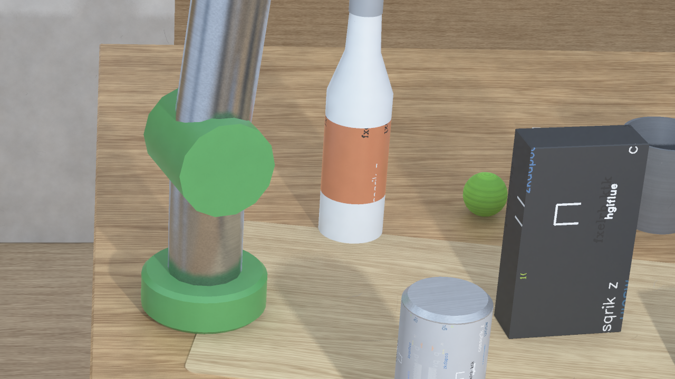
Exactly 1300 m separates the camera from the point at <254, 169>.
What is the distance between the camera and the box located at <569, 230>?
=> ~1344 mm
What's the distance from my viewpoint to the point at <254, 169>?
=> About 1313 mm, going by the photo. Is 1300 m a typo?
